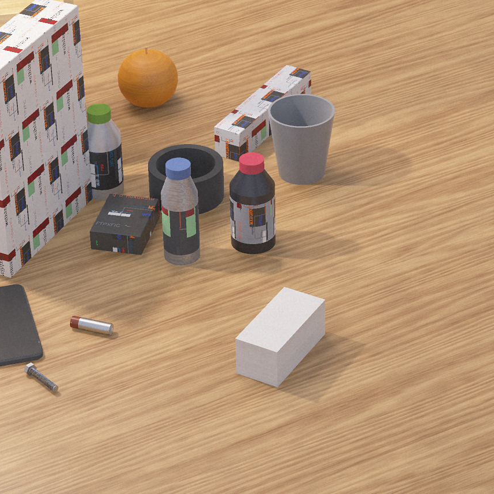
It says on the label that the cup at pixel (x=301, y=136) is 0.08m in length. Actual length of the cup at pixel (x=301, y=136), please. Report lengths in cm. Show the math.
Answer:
Actual size ≈ 8.0 cm (your figure)
No estimate is needed, so the answer is 8.0 cm.
